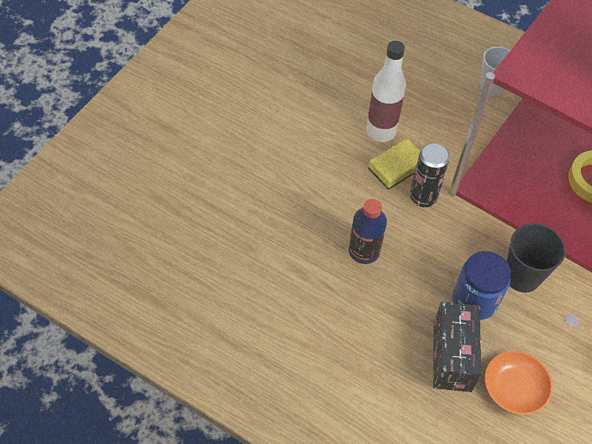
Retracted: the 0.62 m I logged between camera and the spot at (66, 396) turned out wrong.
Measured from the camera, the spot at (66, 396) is 2.33 m away.
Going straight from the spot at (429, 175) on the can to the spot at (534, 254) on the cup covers 0.23 m.
